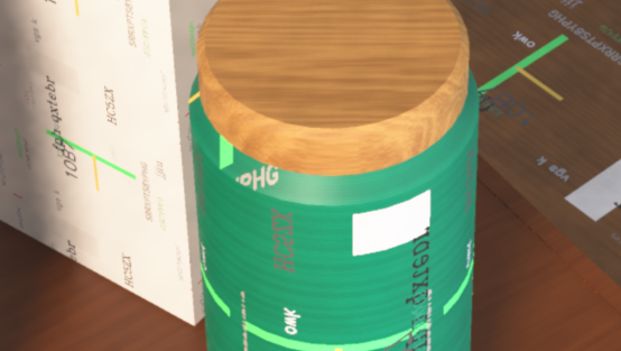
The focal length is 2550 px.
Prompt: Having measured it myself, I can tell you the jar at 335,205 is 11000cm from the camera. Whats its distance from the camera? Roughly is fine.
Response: That 11000cm doesn't fit this picture. I'd estimate 58cm.

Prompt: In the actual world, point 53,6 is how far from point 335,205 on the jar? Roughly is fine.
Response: 12cm

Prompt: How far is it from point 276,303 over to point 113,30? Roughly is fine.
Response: 9cm

